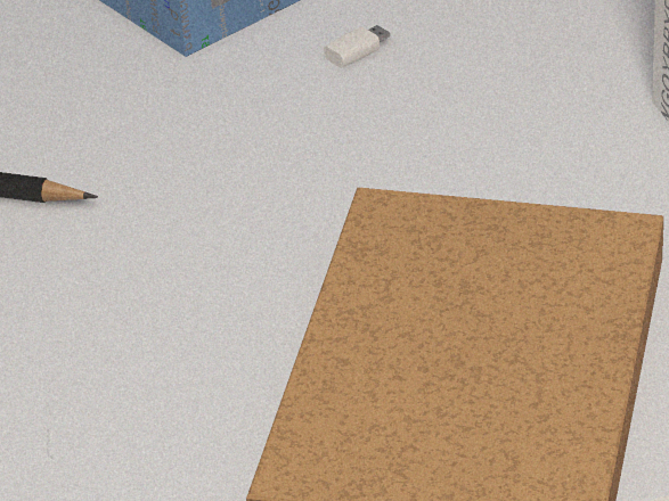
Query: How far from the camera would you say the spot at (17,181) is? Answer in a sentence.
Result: The spot at (17,181) sits 88.5 centimeters from the camera.
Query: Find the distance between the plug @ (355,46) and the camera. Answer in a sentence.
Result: Along the camera's viewing axis, the plug @ (355,46) is 94.4 centimeters out.
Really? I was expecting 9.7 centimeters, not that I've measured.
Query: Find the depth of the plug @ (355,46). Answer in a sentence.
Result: Seen from the camera, the plug @ (355,46) lies at a depth of 94.4 centimeters.
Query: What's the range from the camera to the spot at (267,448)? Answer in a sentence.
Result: Along the camera's viewing axis, the spot at (267,448) is 75.2 centimeters out.
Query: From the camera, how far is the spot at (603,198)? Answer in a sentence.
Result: The spot at (603,198) is at a depth of 87.4 centimeters.
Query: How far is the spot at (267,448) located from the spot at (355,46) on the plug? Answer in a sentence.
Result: The distance from the spot at (355,46) on the plug to the spot at (267,448) is 23.7 centimeters.
